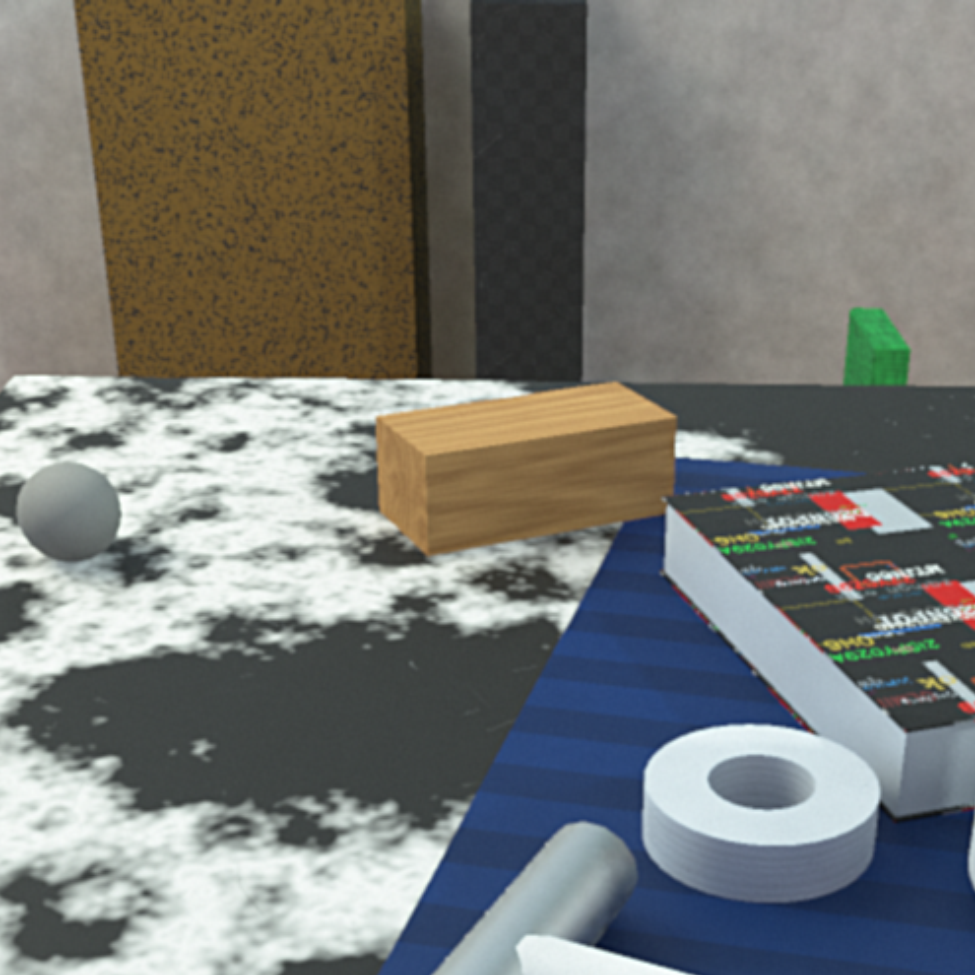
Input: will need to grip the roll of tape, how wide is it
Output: 65 mm
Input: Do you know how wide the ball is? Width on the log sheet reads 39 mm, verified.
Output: 39 mm
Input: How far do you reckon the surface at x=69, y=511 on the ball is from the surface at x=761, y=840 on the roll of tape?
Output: 331 mm
